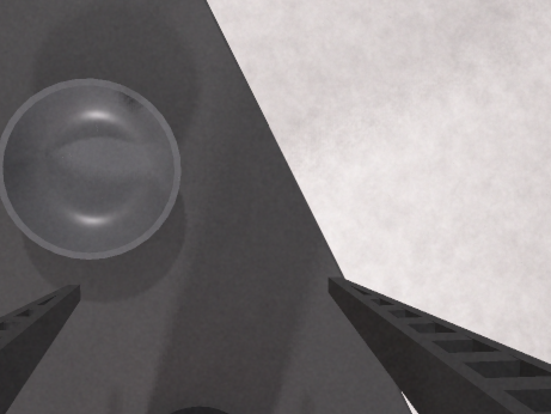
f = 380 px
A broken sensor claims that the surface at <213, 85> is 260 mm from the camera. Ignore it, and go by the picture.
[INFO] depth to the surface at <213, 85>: 187 mm
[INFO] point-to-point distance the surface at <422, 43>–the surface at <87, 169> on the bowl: 1261 mm
